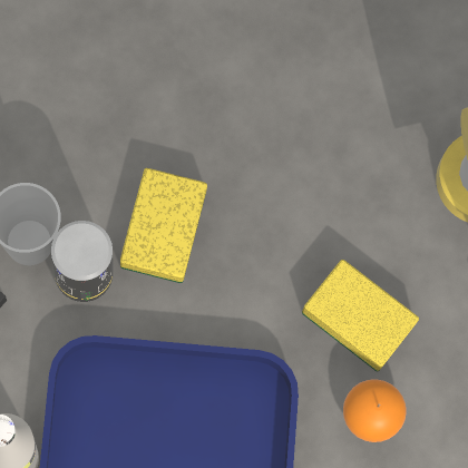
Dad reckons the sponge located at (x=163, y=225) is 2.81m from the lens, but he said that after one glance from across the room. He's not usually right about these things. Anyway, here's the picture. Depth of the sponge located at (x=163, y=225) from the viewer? 2.26m
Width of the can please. 0.06m
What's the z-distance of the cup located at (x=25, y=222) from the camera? 2.29m
